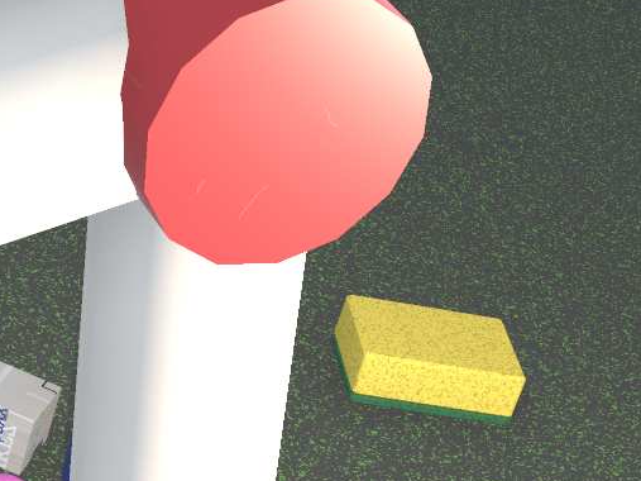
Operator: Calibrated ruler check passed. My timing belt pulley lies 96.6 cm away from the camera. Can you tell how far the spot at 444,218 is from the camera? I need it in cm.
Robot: Roughly 182.2 cm.
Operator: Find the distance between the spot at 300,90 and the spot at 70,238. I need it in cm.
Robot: Roughly 99.3 cm.
